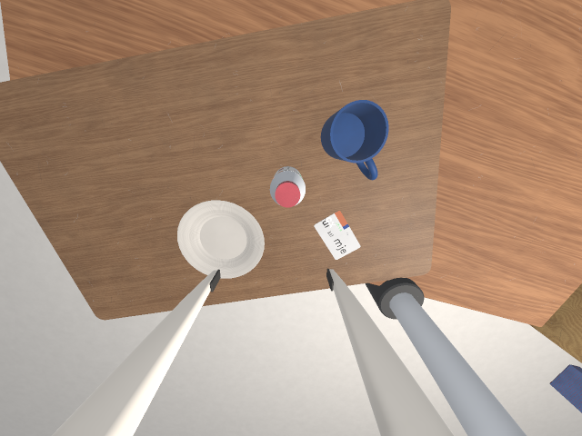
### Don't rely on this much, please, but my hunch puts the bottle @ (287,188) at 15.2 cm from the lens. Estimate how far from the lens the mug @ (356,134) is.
Somewhere near 31.4 cm.

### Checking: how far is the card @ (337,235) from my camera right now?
Roughly 37.3 cm from the viewpoint.

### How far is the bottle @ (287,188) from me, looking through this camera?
23.6 cm or so.

